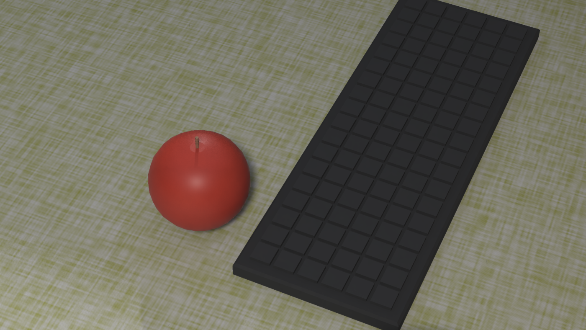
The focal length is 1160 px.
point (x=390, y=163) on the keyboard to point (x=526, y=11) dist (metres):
0.25
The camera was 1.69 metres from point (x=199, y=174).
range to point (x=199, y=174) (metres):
1.69
